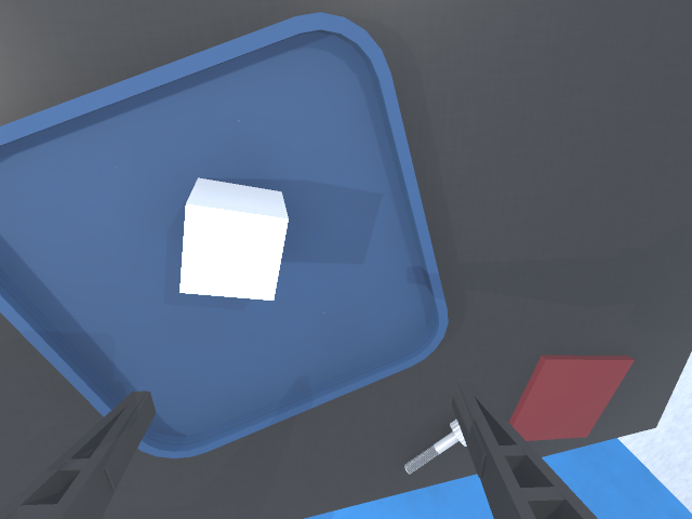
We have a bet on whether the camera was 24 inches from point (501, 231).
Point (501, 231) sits 9.2 inches from the camera.
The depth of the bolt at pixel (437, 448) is 11.7 inches.
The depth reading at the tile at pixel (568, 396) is 12.4 inches.
